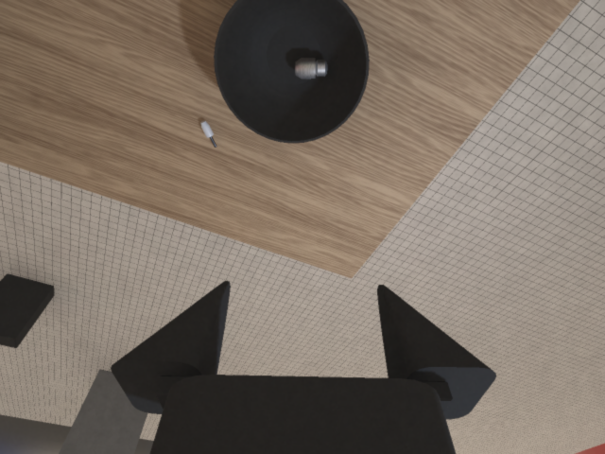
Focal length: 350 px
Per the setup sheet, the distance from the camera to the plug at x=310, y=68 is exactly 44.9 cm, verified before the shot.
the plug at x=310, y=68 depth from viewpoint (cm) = 44.9
